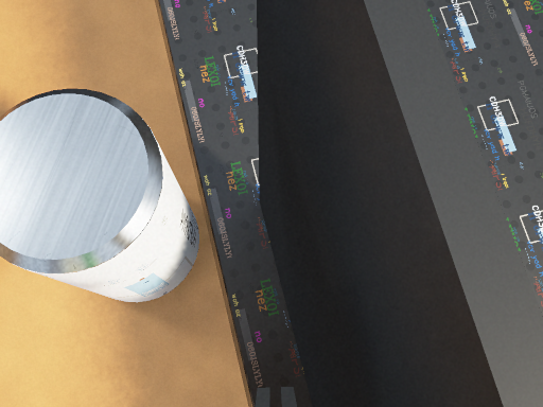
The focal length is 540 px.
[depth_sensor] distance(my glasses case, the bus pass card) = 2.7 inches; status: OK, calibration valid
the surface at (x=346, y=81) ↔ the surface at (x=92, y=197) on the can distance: 5 inches
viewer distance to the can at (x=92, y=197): 7 inches
